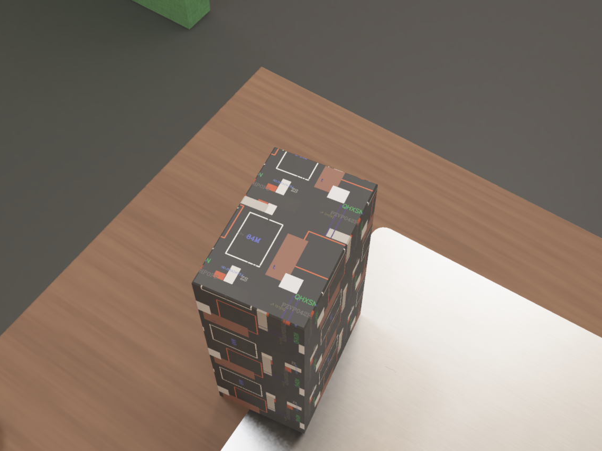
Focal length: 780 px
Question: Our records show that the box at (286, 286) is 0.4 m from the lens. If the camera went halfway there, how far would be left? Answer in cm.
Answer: 20

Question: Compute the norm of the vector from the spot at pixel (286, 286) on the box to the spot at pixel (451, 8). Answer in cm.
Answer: 141.1

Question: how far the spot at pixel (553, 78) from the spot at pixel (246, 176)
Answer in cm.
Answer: 110.6

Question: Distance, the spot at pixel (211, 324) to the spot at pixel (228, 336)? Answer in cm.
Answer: 1.2

